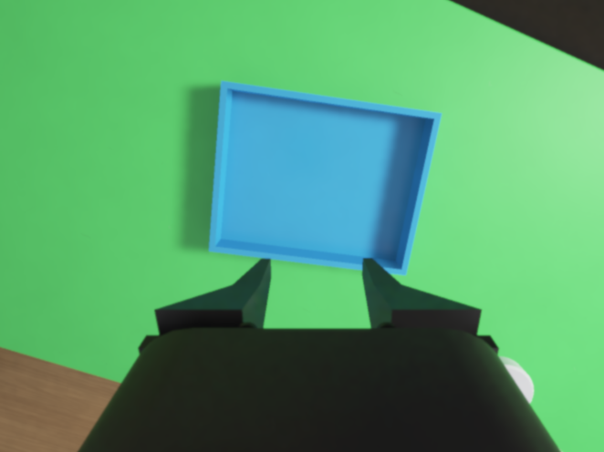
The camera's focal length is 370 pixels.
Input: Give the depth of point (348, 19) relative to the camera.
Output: around 36 cm
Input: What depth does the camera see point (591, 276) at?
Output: around 43.5 cm
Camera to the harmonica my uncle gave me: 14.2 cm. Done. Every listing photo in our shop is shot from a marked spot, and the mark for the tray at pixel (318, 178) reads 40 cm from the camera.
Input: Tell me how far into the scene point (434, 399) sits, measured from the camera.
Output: around 6.4 cm
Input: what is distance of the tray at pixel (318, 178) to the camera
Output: 40 cm
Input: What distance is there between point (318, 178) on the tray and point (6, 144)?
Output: around 33.5 cm
